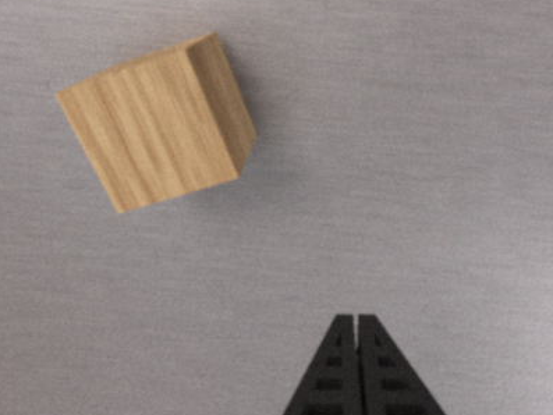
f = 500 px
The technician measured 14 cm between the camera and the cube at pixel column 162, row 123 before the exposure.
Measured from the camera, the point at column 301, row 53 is 16.4 cm away.
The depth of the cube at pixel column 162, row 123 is 14 cm.
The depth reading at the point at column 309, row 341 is 21.9 cm.
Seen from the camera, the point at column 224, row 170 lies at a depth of 14.5 cm.
